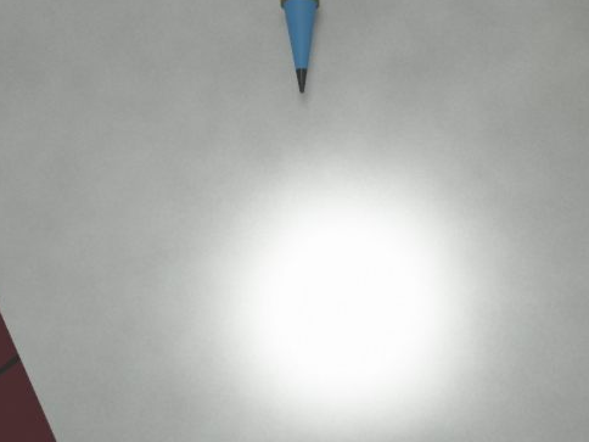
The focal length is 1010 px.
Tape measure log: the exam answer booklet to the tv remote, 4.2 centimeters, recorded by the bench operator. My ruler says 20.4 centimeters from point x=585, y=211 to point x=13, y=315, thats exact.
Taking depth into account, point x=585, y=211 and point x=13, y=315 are 20.4 centimeters apart.
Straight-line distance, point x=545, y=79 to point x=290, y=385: 14.2 centimeters.
